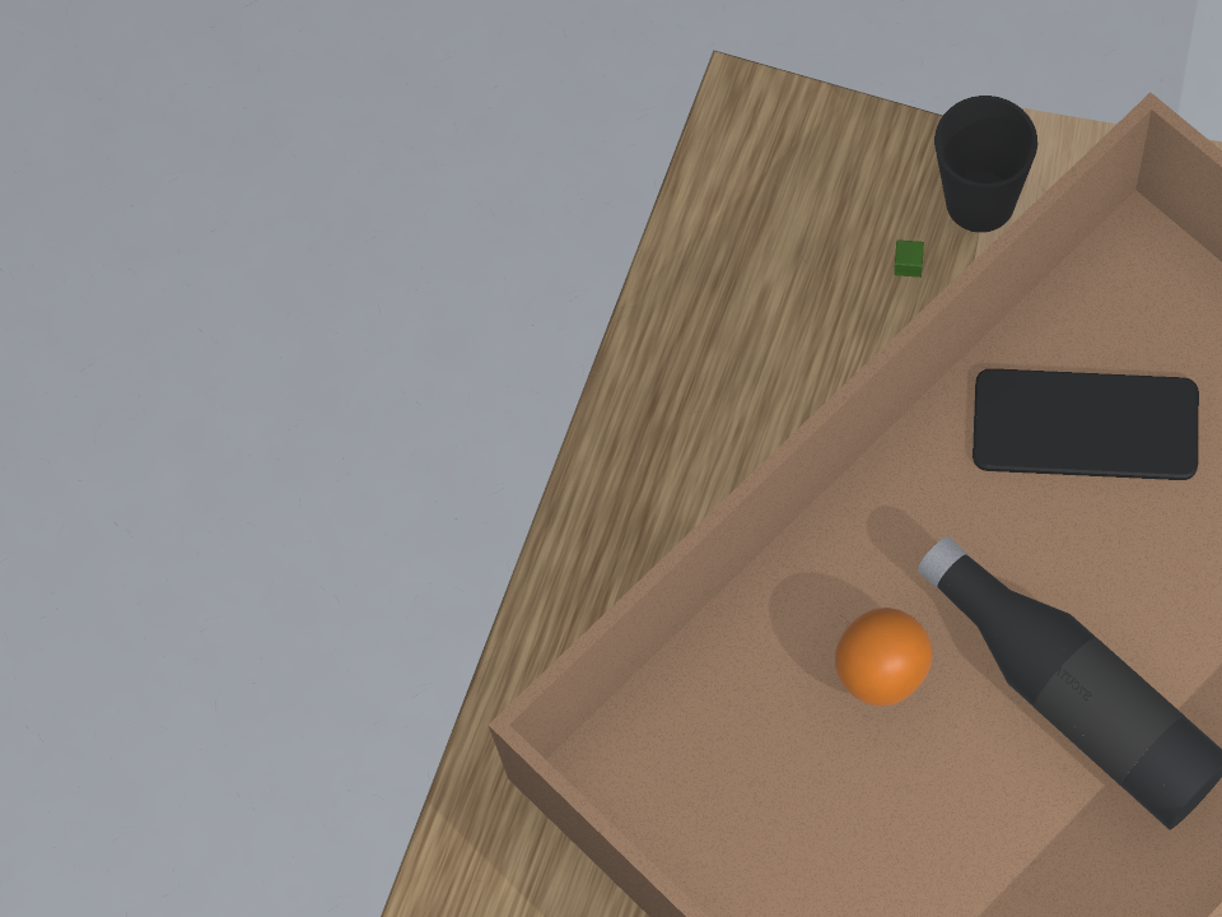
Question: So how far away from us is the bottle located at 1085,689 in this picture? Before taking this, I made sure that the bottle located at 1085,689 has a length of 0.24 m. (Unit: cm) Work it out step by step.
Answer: Physical size ≈ 24.0 cm, as given
Edge pixels: (930, 550), (1203, 796)
Size in the image = √((1203 - 930)² + (796 - 550)²) = 367 px
Focal length ≈ 3070 px
Depth = focal length × physical size / size in the image = 3070 × 24.0 / 367 = 200.8 cm
